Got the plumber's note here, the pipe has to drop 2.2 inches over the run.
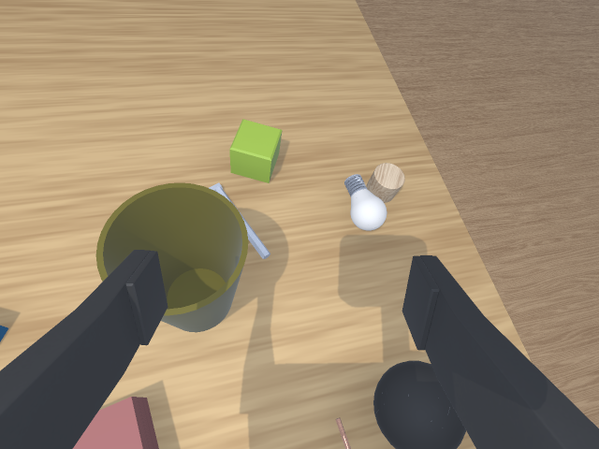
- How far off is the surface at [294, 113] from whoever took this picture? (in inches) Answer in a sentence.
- The camera is separated from the surface at [294, 113] by 14.3 inches.
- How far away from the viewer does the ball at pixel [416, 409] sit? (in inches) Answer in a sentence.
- The ball at pixel [416, 409] is at a depth of 7.8 inches.
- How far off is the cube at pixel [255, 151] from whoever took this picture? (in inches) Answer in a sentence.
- The cube at pixel [255, 151] sits 11.3 inches from the camera.
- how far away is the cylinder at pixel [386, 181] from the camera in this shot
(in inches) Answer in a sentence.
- The cylinder at pixel [386, 181] has a depth from the camera of 12.1 inches.
